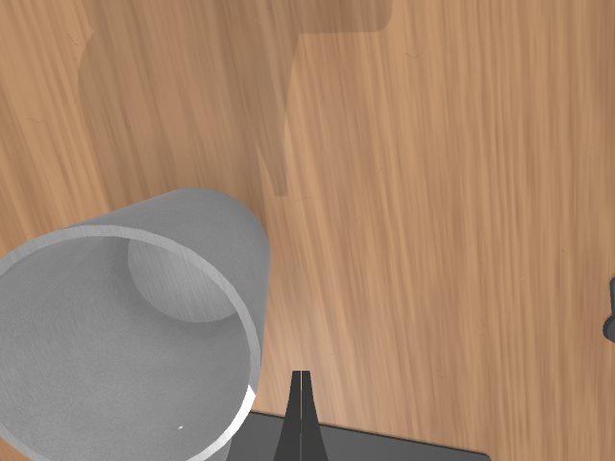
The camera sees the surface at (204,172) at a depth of 0.193m.
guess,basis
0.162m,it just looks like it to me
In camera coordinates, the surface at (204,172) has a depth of 0.193m.
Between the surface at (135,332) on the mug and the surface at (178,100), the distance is 0.123m.
